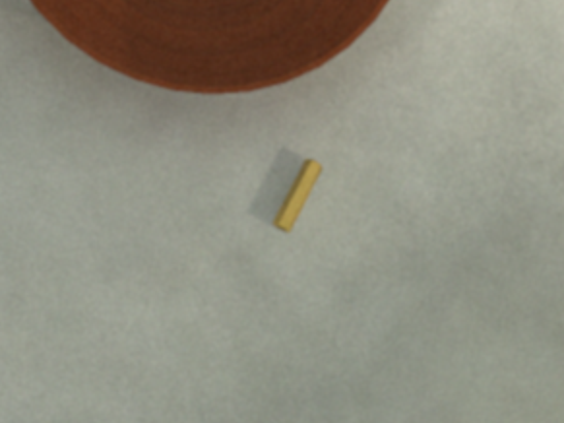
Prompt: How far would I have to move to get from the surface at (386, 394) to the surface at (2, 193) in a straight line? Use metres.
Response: 0.2 meters

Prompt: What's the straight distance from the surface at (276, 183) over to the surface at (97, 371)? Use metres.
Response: 0.12 meters

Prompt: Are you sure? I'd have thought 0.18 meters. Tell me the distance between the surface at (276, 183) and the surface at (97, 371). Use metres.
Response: 0.12 meters

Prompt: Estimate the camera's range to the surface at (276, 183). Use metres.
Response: 0.4 meters

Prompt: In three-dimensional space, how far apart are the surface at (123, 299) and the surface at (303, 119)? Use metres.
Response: 0.12 meters

